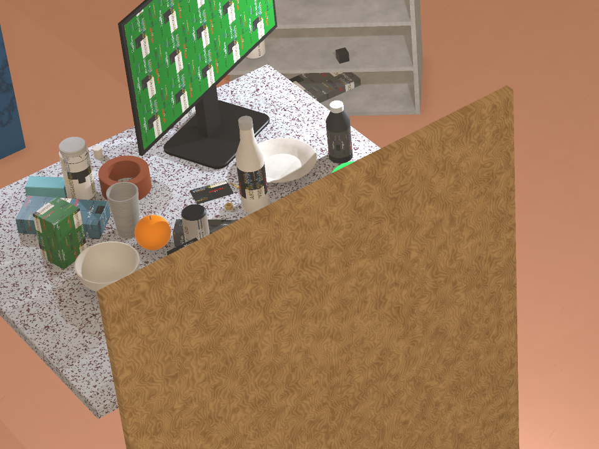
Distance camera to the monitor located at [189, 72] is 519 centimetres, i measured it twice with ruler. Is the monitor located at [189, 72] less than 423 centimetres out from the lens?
no
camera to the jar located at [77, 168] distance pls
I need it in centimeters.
516 centimetres
